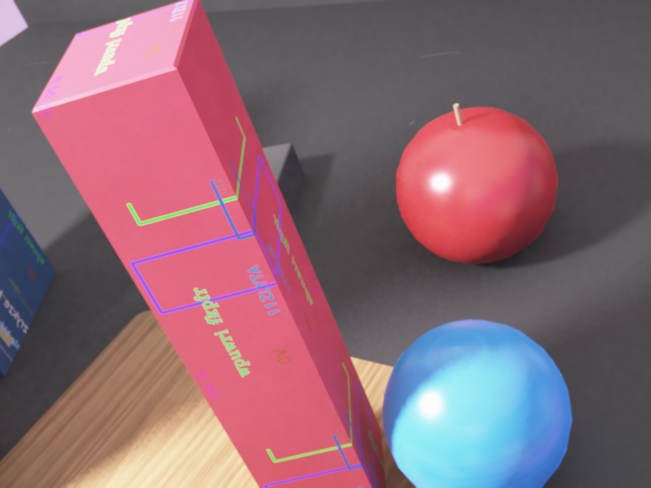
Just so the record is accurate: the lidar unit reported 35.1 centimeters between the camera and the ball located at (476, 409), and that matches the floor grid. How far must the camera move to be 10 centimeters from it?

25.1 centimeters

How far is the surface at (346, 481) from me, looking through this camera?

~39.1 centimeters

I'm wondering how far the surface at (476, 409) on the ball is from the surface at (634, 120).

~36.2 centimeters

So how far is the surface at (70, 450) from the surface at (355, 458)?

~23.6 centimeters

